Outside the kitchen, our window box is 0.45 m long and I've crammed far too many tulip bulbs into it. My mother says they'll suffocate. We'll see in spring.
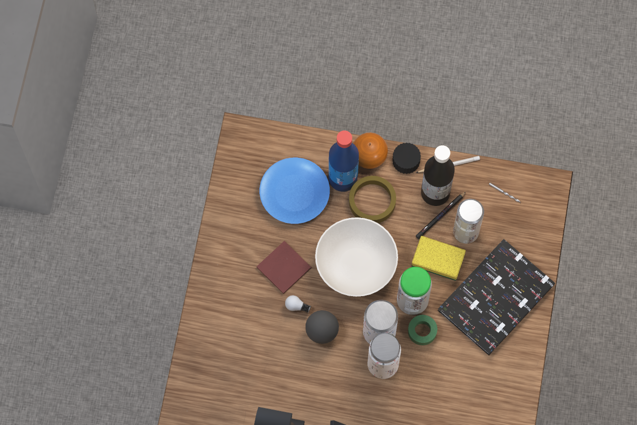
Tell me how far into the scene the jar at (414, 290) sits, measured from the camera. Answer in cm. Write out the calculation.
Physical span ≈ 6.2 cm
Endpoints: (398, 288), (429, 293)
Apparent span = √((429 - 398)² + (293 - 288)²) = 31 px
Focal length ≈ 1890 px
Distance = focal length × physical span / apparent span = 1890 × 6.2 / 31 = 378.0 cm
